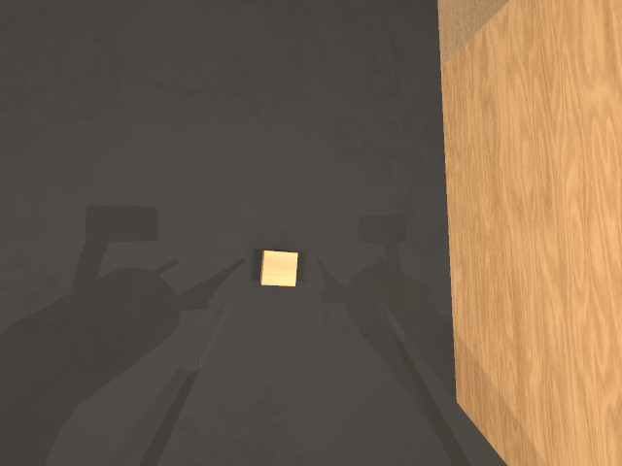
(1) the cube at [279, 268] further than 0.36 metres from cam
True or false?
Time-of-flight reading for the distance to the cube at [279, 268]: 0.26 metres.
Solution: False.
